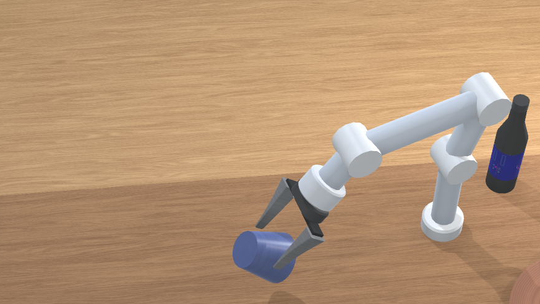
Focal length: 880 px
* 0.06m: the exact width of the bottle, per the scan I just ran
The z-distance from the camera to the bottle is 1.72m.
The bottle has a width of 0.06m.
